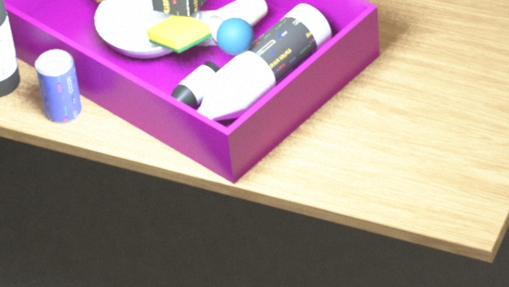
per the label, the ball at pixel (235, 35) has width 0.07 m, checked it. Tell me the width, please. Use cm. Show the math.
Physical span ≈ 7.0 cm (your figure)
No estimate is needed, so the answer is 7.0 cm.
